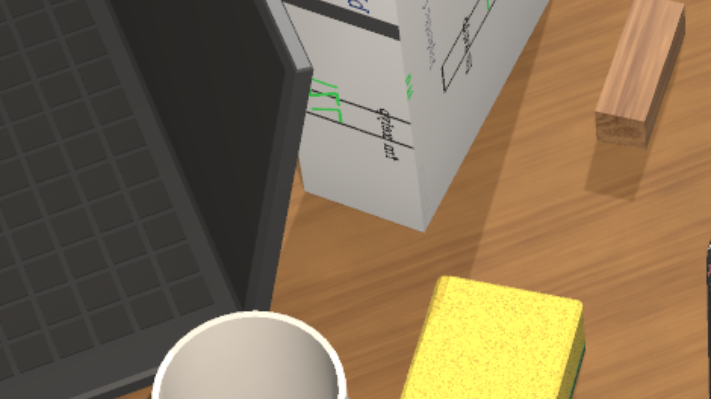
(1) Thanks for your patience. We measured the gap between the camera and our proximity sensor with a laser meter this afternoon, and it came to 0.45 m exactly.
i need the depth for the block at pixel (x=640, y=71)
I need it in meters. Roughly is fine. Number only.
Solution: 1.9
